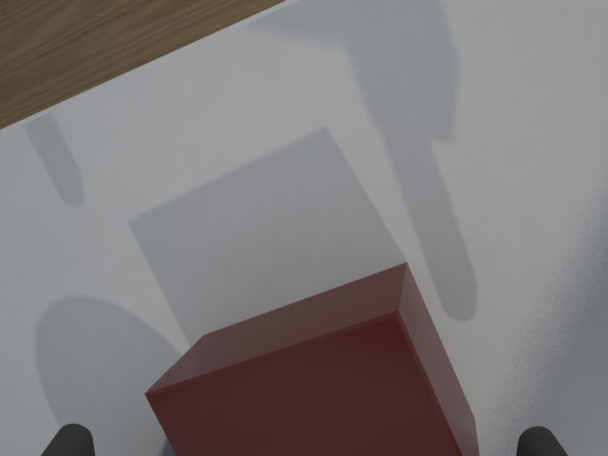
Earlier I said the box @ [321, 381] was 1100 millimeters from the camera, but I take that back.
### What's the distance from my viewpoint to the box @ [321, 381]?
118 millimeters

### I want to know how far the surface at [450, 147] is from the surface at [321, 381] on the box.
70 millimeters

